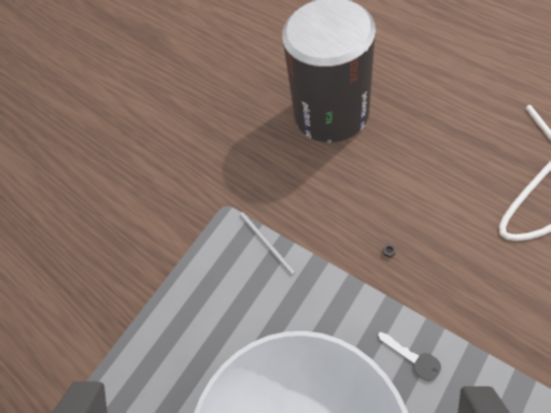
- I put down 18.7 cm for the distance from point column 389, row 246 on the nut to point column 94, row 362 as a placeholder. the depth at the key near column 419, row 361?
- approx. 34.8 cm
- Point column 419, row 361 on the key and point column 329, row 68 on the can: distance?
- approx. 23.1 cm
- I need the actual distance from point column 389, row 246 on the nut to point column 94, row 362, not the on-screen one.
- approx. 26.1 cm
